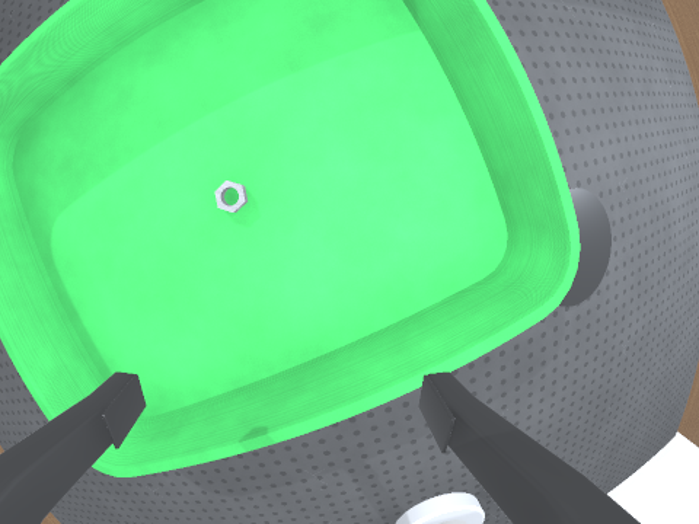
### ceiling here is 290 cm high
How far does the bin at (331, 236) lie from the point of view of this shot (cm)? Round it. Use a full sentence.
The camera sees the bin at (331, 236) at a depth of 19 cm.

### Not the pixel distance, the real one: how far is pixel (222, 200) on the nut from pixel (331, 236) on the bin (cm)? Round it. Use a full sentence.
From pixel (222, 200) on the nut to pixel (331, 236) on the bin it is 7 cm.

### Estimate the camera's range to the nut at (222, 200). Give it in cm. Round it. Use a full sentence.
Along the camera's viewing axis, the nut at (222, 200) is 17 cm out.

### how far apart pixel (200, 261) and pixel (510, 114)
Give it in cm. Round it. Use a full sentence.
In the real scene, pixel (200, 261) and pixel (510, 114) are separated by 19 cm, point to point.

